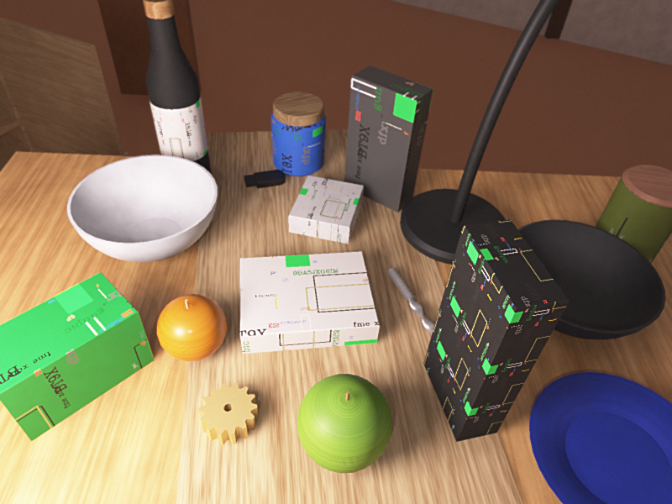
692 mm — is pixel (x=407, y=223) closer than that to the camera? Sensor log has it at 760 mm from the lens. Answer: No
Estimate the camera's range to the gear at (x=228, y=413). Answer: Depth: 533 mm.
